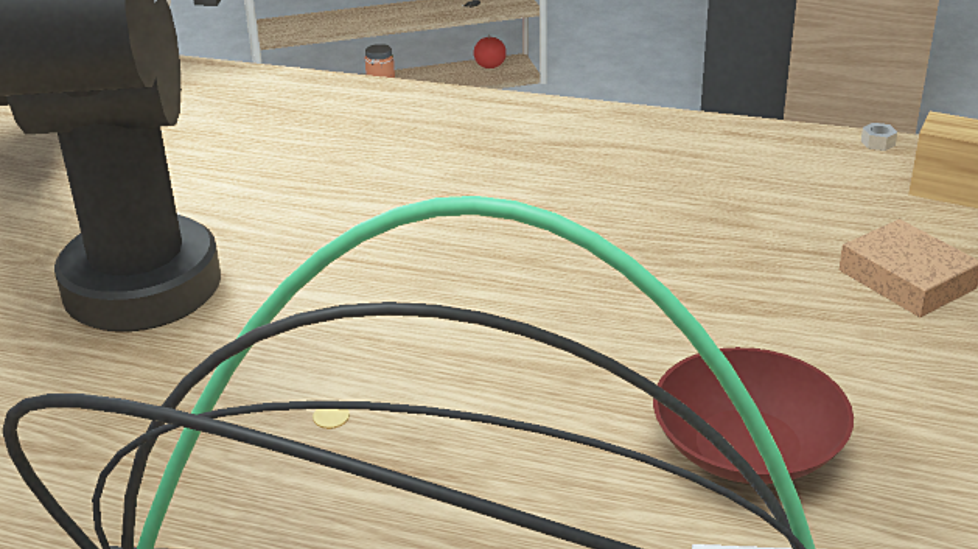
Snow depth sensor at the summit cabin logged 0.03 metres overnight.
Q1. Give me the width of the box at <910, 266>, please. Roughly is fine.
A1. 0.08 metres

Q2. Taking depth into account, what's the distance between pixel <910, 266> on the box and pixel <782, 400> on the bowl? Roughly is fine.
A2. 0.17 metres

